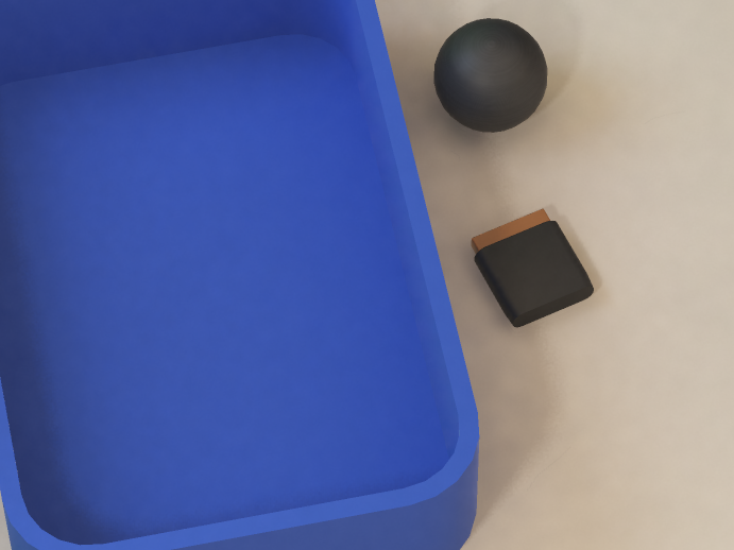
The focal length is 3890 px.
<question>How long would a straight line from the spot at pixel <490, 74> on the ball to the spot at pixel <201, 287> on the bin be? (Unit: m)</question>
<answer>0.13 m</answer>
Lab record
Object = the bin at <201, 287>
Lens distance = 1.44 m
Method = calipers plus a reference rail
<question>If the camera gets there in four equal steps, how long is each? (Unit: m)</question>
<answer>0.36 m</answer>
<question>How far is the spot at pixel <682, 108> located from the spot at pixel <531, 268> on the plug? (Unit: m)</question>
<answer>0.1 m</answer>
